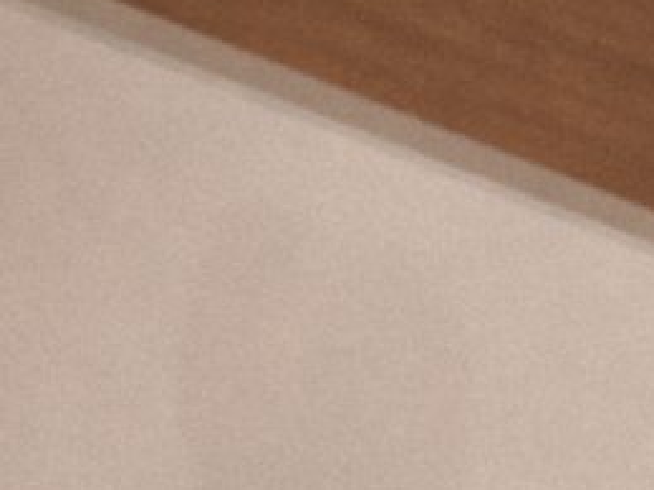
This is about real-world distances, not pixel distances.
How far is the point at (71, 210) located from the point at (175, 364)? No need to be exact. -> Around 0.04m.
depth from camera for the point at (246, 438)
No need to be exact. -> Around 0.31m.
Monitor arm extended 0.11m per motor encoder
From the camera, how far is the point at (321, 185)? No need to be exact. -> Around 0.29m.
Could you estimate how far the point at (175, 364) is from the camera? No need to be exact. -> Around 0.31m.
